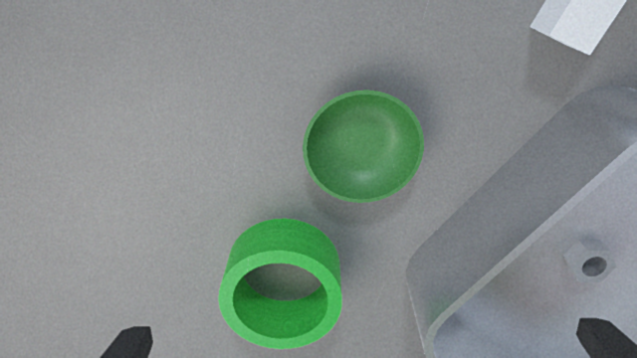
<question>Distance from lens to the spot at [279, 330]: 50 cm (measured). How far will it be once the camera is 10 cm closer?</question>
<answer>40 cm</answer>
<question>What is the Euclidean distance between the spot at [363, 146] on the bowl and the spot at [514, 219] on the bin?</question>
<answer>approximately 14.3 cm</answer>
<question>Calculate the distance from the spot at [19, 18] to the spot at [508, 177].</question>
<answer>approximately 44.2 cm</answer>
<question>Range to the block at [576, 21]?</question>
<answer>approximately 37.7 cm</answer>
